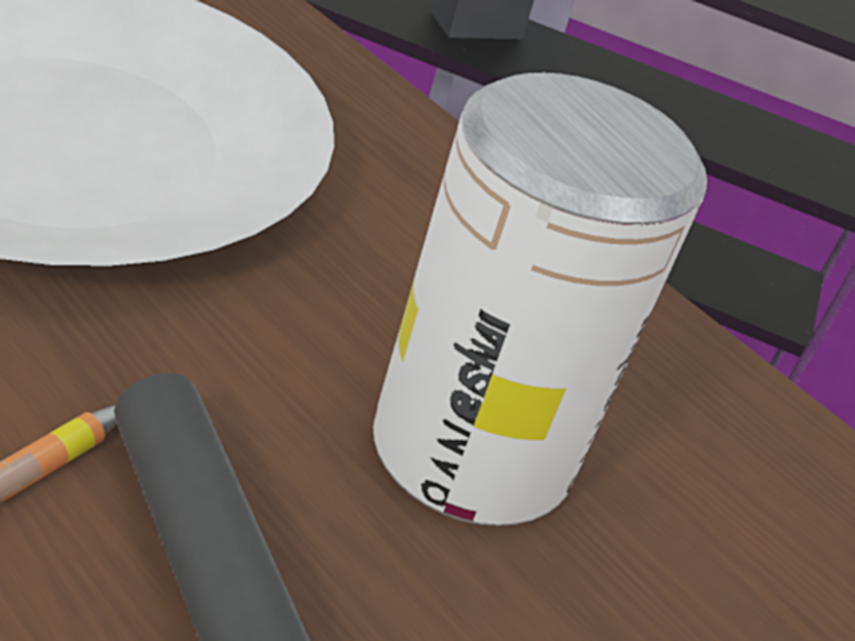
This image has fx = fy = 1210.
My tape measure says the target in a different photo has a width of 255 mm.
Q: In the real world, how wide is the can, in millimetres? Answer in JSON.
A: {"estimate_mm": 64}
